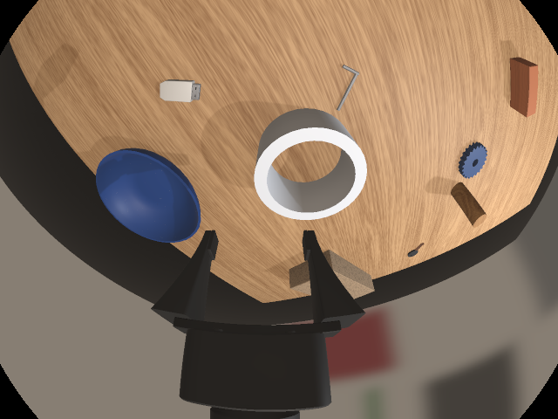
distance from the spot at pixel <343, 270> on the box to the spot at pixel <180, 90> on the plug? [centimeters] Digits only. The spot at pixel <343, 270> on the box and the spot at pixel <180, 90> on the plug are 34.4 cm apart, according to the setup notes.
34.4

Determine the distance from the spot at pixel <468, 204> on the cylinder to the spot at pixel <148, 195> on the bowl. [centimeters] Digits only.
45.1

